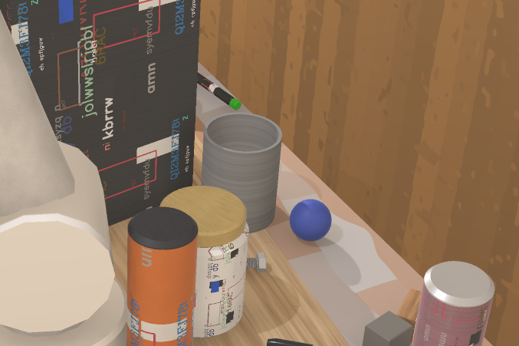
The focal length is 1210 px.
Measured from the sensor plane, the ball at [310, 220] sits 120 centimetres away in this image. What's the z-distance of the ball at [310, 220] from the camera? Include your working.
Depth ≈ 120.0 cm (given)
No estimate is needed, so the answer is 120.0 cm.
